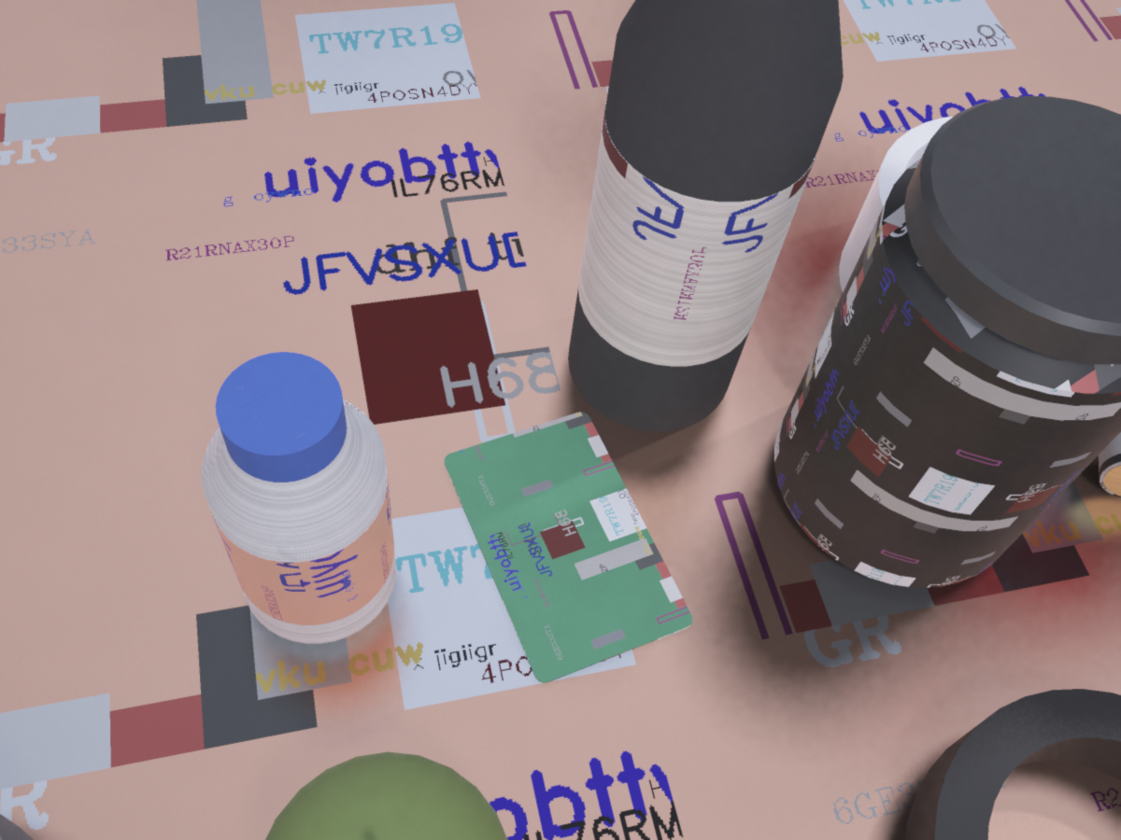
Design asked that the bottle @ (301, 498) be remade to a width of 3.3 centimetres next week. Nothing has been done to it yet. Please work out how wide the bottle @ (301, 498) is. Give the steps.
Distance from the camera: about 28.6 cm
Edge pixels: (218, 527), (385, 466)
Size in the image = sqrt((385 - 218)^2 + (527 - 466)^2) = 178 px
Focal length: about 1100 px
Actual size = distance from the camera * size in the image / focal length = 28.6 * 178 / 1100 = 4.6 cm
